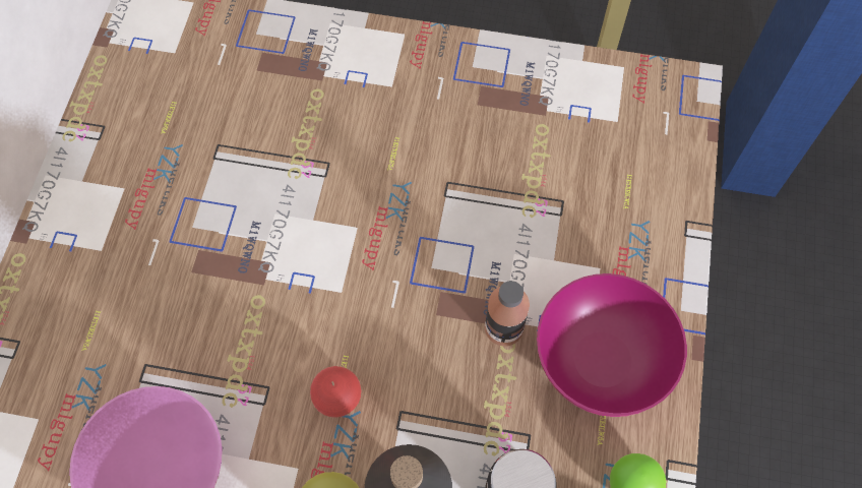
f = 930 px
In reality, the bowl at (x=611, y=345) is 185 millimetres wide.
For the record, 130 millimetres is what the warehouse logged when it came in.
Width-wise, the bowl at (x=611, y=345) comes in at 130 millimetres.
